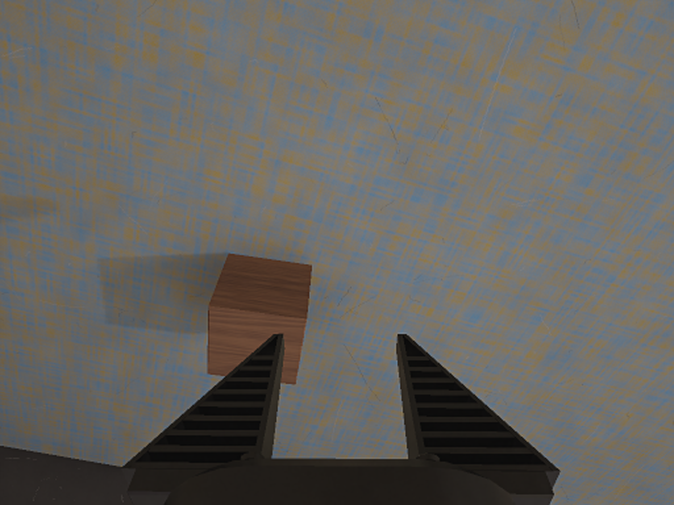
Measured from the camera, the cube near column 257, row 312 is 21.4 cm away.
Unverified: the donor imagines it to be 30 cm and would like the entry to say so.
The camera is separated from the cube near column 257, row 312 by 21.4 cm.
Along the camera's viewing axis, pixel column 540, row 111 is 20.7 cm out.
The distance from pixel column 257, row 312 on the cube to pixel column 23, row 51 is 14.9 cm.
